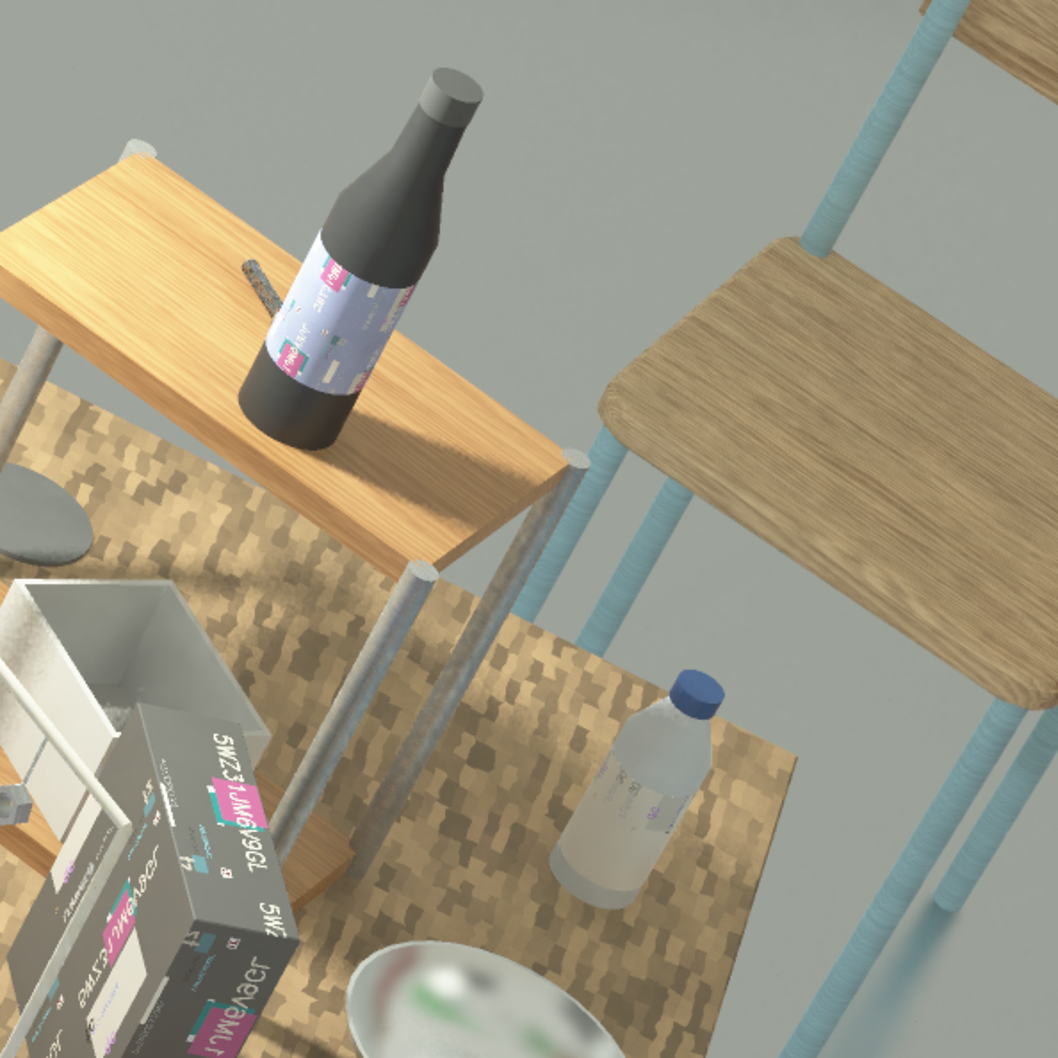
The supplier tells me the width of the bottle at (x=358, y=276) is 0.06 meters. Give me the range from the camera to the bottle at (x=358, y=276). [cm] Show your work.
True size ~ 6.0 cm, as given
Edge pixels: (320, 231), (418, 281)
Size in the image = sqrt((418 - 320)**2 + (281 - 231)**2) = 110 px
Focal length ~ 7250 px
Depth = focal length * true size / size in the image = 7250 * 6.0 / 110 = 395.5 cm
